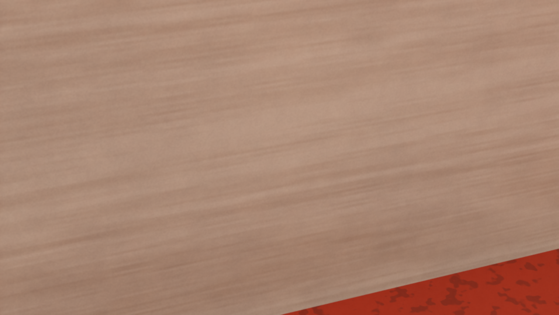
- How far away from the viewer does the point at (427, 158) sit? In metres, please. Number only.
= 0.392
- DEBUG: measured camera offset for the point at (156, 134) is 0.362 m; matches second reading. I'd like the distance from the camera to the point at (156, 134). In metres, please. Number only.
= 0.362
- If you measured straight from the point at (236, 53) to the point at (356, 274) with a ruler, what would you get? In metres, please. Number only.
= 0.125
